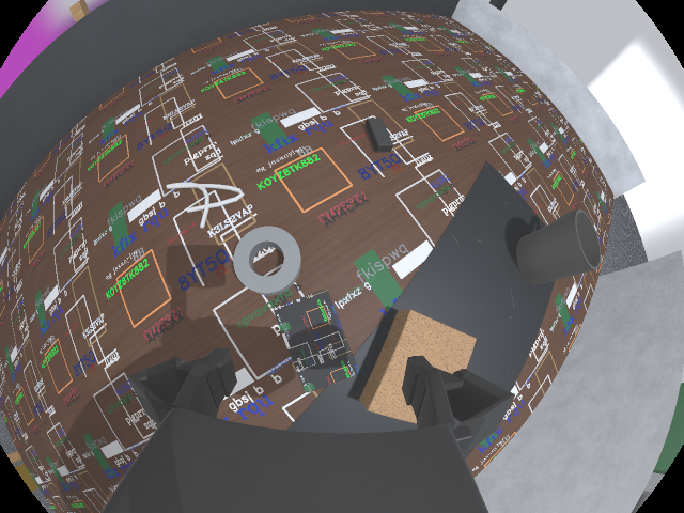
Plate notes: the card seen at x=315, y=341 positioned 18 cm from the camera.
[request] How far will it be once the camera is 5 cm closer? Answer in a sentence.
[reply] That would be 13 cm.
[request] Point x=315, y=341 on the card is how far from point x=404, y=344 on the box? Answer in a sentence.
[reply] It comes to 6.8 cm.
